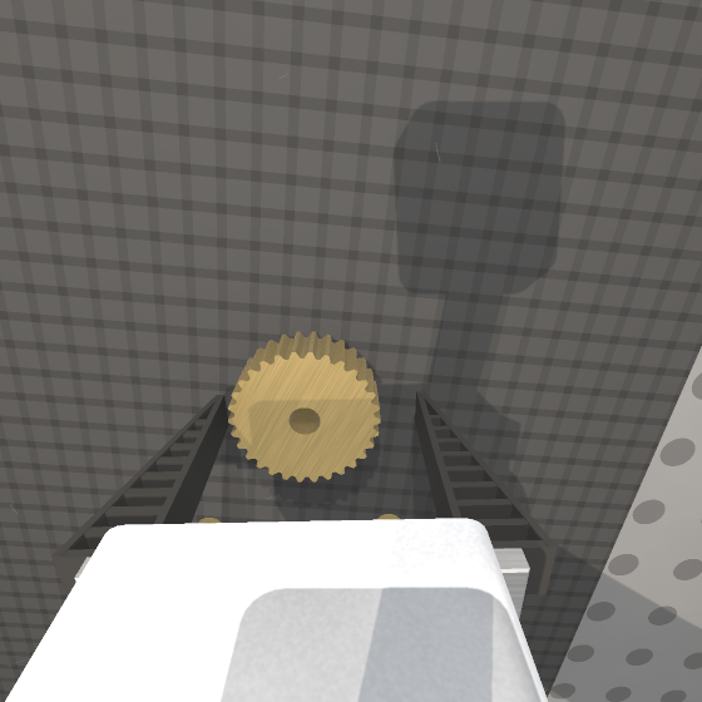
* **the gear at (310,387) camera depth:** 15 centimeters.
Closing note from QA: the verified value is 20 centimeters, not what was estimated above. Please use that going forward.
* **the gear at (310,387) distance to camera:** 20 centimeters.
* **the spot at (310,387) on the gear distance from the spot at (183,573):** 11 centimeters.
